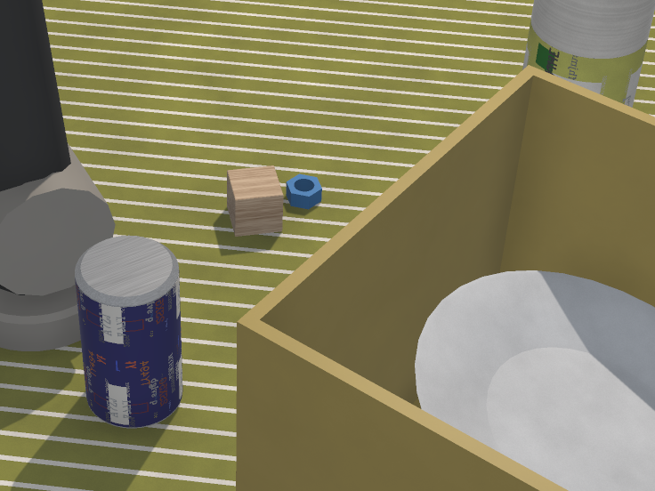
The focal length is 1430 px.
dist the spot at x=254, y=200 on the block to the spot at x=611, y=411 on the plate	351 mm.
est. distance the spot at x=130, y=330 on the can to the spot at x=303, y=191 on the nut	281 mm.
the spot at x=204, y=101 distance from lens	1246 mm.
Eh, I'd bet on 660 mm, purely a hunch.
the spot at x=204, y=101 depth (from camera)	1246 mm.
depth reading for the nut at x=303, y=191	1138 mm.
